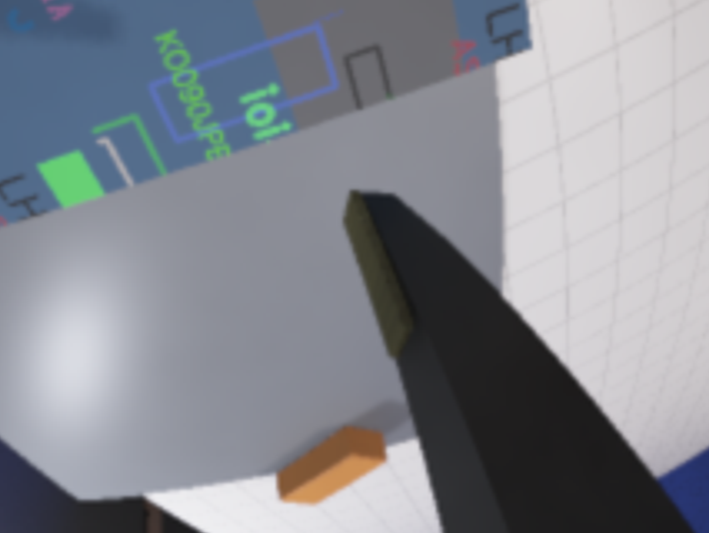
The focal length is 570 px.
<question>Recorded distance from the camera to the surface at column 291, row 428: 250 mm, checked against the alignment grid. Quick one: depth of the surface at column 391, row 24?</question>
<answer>About 116 mm.</answer>
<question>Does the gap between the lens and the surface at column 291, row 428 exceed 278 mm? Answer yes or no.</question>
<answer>No.</answer>
